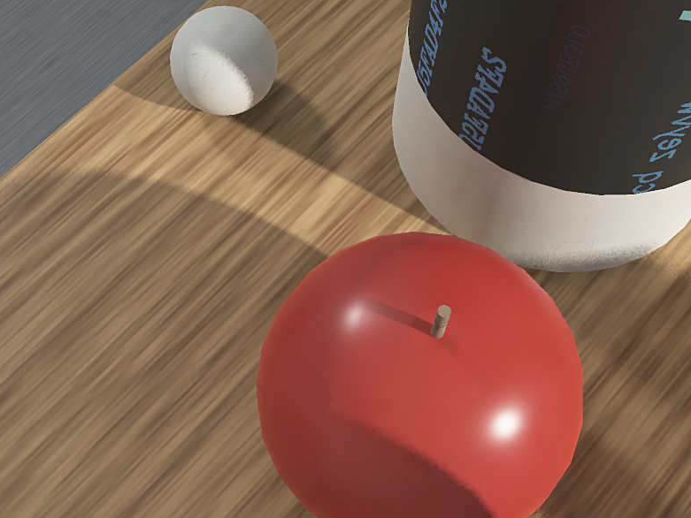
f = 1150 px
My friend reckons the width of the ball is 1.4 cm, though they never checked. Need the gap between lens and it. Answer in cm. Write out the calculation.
Actual span ≈ 2.8 cm
Opposite edges: (170, 60), (277, 60)
Span in the image = 277 − 170 = 107 px
Depth = focal length × actual span ÷ span in the image = 1150 × 2.8 ÷ 107 = 30.1 cm
